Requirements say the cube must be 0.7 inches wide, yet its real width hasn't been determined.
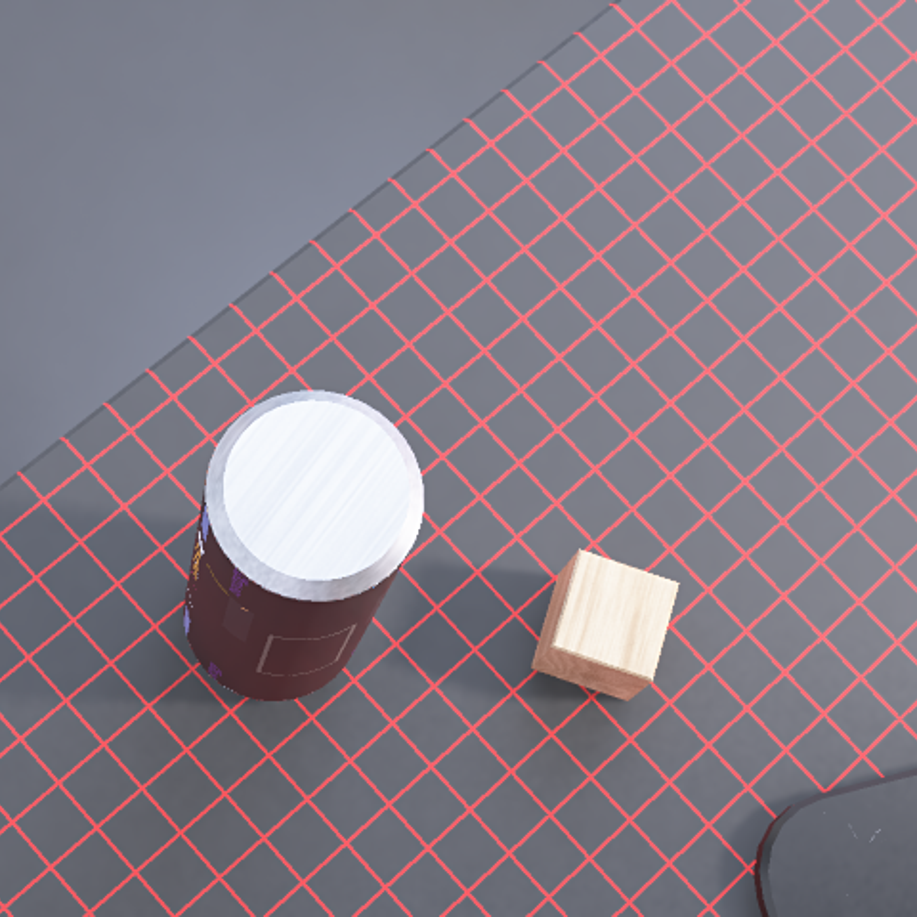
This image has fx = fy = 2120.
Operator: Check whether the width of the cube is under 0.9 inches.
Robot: no
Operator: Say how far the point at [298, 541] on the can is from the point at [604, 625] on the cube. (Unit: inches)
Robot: 5.6 inches
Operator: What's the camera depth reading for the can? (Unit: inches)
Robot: 19.8 inches
